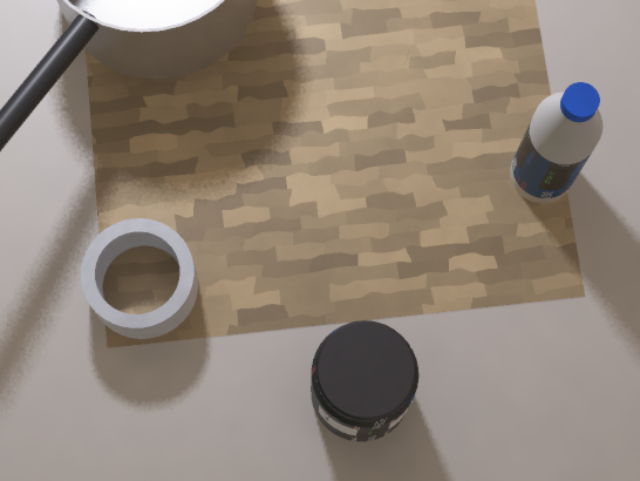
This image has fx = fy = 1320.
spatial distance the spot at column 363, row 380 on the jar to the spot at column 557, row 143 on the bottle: 10.1 inches
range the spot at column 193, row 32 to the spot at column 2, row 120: 7.5 inches
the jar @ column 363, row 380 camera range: 42.3 inches
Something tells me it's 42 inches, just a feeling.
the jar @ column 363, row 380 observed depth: 42.3 inches
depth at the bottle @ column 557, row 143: 43.7 inches
